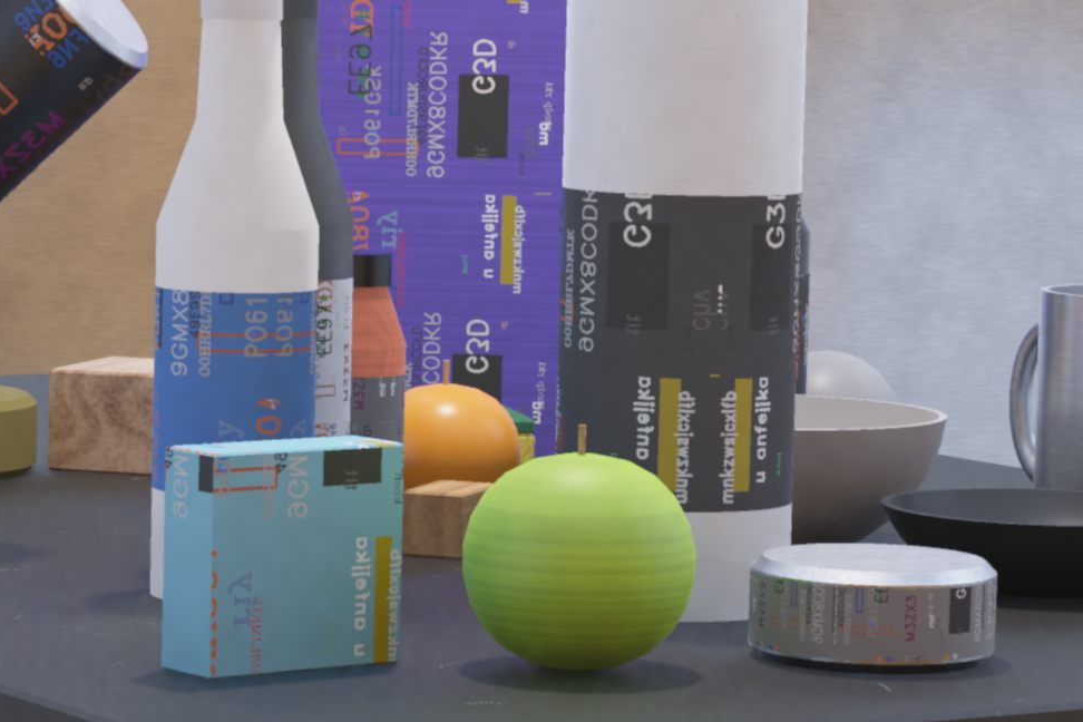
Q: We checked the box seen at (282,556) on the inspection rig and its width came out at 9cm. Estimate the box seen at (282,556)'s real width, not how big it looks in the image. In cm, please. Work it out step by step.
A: Physical span ~ 9.0 cm (as stated)
Answer: 9.0 cm
